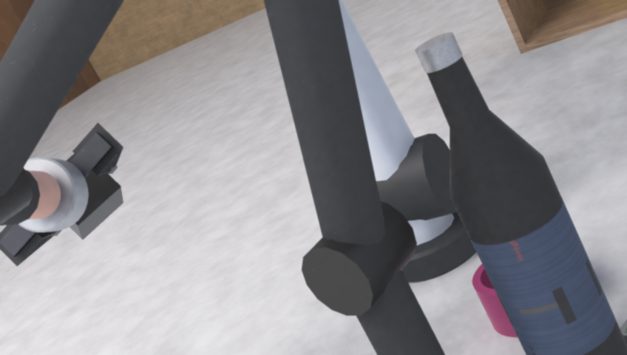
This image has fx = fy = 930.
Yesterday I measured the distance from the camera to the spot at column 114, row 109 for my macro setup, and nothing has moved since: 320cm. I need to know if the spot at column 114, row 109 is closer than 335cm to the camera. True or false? True.
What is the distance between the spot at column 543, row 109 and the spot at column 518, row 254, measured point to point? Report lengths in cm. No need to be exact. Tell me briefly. 62cm
